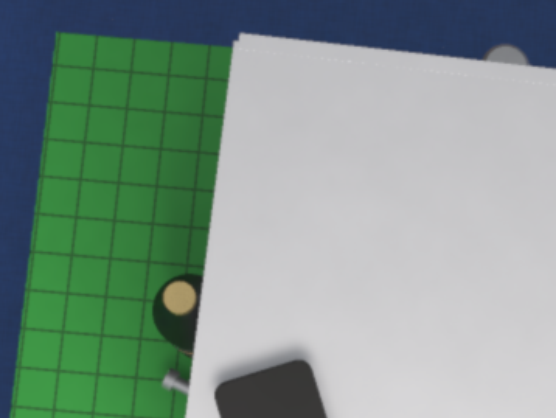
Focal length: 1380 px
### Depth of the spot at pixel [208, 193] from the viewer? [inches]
64.1 inches

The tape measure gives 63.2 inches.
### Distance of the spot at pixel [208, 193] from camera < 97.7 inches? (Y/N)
Y

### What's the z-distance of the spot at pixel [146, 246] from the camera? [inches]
62.8 inches

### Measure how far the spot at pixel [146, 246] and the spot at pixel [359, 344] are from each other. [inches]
26.2 inches

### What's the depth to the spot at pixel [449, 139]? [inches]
39 inches

